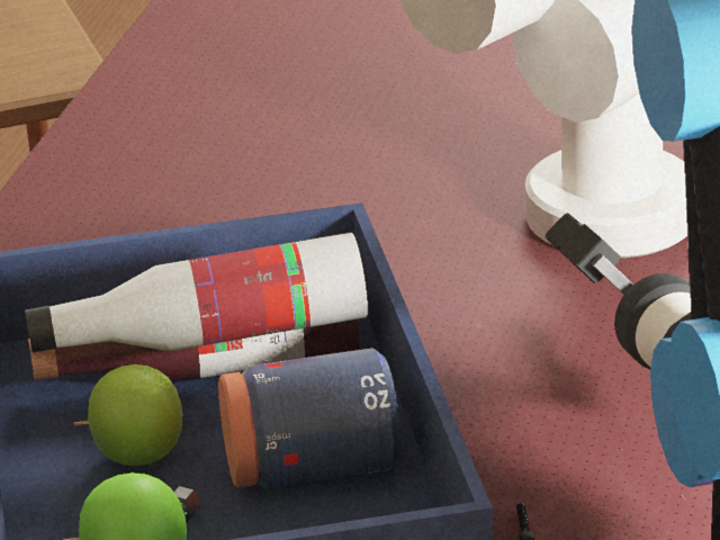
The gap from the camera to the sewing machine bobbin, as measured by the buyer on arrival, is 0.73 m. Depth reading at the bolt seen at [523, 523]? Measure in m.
1.54 m
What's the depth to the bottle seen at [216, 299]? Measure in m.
1.62 m
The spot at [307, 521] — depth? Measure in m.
1.56 m
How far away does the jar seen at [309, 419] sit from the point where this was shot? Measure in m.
1.55 m
